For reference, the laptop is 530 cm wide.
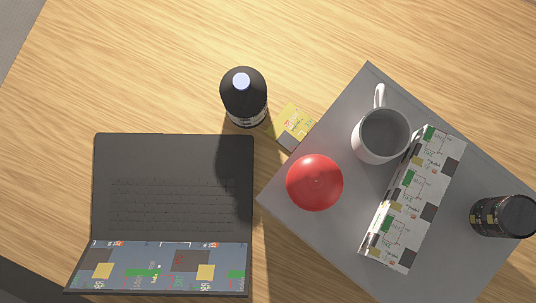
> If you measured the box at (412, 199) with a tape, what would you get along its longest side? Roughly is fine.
18 cm.
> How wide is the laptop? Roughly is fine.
That 530 cm doesn't fit this picture. I'd estimate 34 cm.
